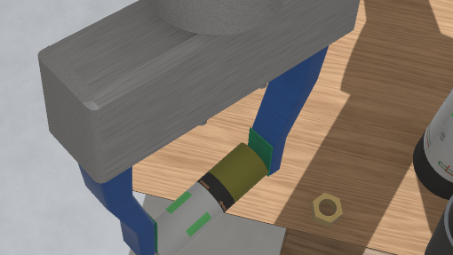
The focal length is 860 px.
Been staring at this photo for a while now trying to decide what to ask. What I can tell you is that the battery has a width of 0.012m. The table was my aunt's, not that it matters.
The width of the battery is 0.012m.
